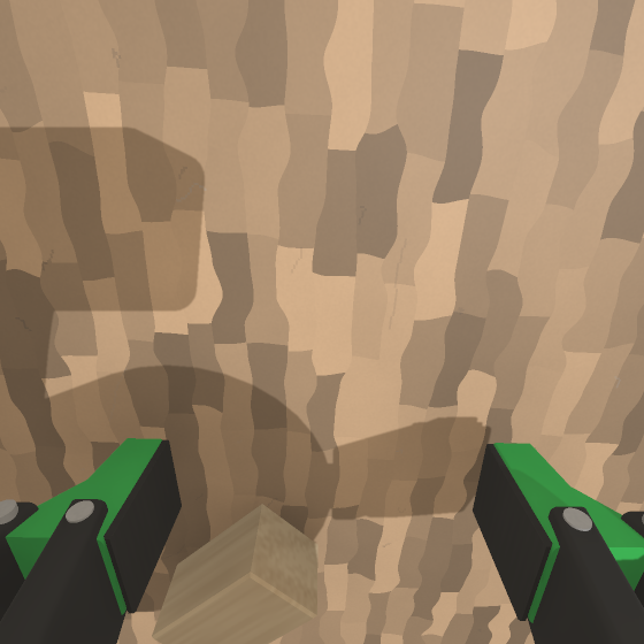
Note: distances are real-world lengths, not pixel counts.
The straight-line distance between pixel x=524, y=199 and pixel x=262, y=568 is 11.7cm.
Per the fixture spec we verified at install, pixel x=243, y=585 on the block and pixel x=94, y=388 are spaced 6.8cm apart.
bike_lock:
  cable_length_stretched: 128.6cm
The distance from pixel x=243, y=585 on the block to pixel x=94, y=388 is 6.8cm.
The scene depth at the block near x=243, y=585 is 10.1cm.
